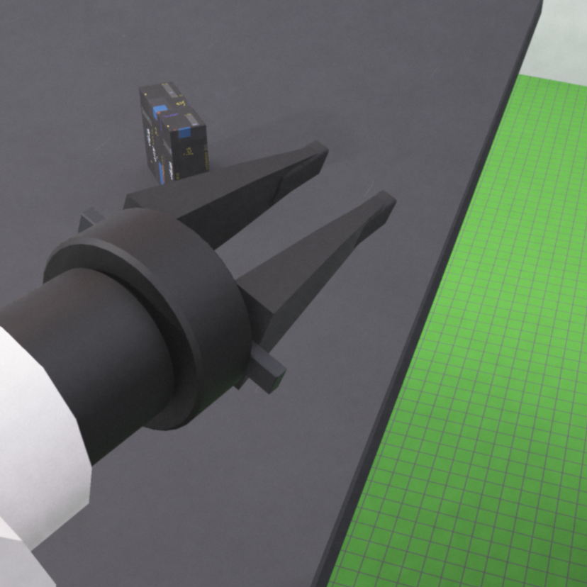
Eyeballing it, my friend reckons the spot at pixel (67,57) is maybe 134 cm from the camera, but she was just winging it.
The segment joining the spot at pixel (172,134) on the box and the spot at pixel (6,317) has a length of 44 cm.
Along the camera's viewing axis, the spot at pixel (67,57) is 98 cm out.
